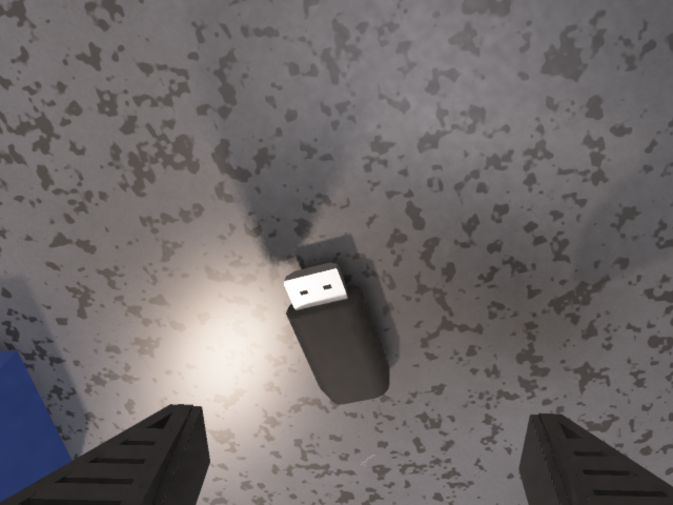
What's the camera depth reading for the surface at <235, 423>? 6.8 inches
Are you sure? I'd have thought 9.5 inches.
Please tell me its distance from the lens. 6.8 inches
